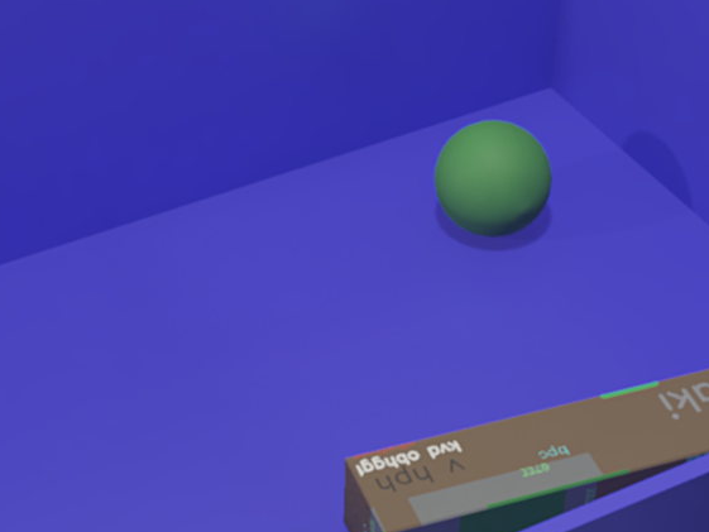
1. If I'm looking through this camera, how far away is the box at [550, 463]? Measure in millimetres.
Around 788 mm.
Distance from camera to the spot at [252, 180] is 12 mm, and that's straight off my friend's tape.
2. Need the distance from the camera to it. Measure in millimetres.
12 mm can't be right. It looks like about 990 mm.
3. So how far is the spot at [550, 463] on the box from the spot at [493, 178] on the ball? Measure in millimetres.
Roughly 181 mm.
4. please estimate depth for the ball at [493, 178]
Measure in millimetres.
The depth is 923 mm.
